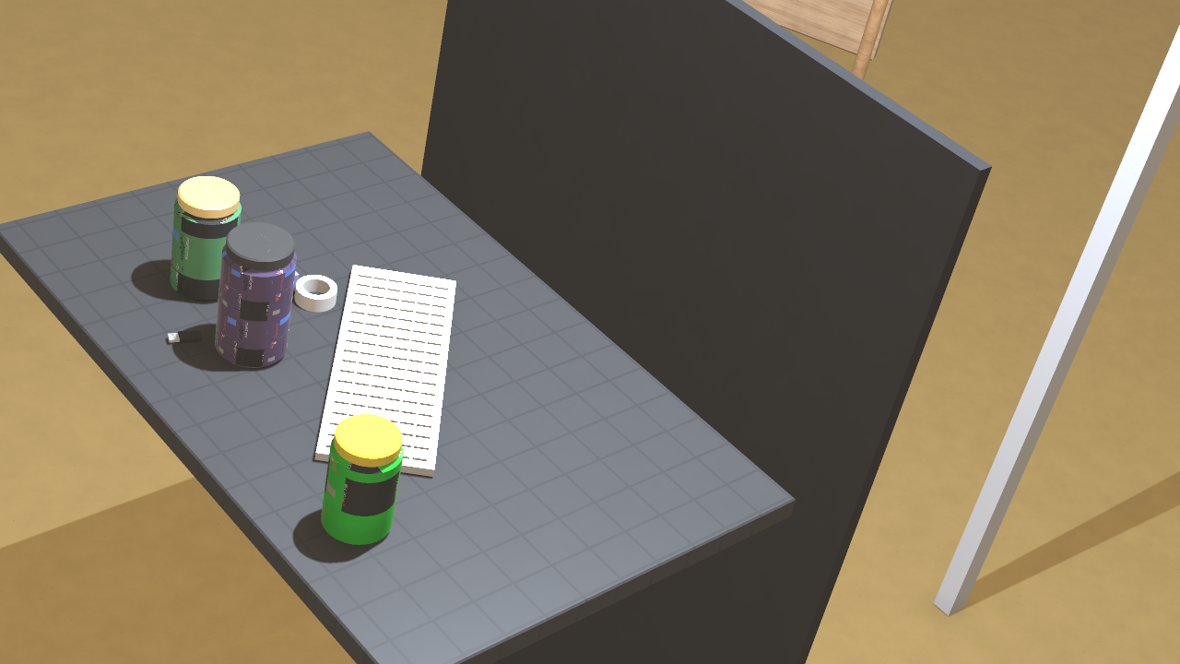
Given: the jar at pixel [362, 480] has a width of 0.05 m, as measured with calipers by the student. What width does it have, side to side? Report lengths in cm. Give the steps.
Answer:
Physical size = 5.0 cm (your figure)
Answer: 5.0 cm
